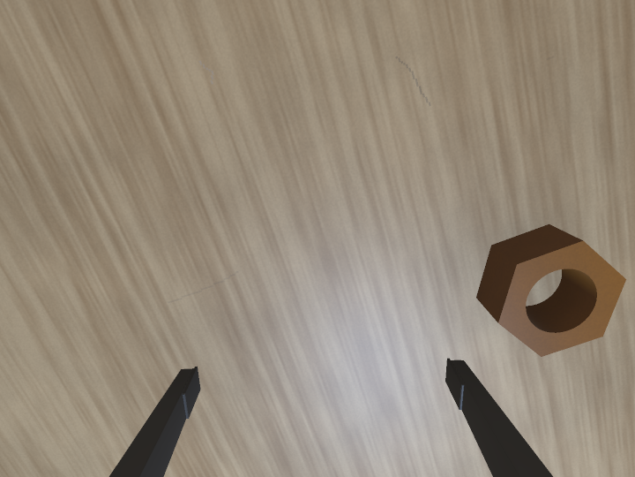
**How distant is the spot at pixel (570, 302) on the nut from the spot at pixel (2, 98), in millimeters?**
213 mm

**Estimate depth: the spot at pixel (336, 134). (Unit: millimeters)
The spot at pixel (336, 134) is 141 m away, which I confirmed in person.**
About 141 mm, going by the photo. Is 141 m a typo?

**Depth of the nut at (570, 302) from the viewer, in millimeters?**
151 mm

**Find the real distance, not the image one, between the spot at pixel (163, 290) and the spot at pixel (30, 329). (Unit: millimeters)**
58 mm

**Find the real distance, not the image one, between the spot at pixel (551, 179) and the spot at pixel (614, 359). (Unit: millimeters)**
86 mm

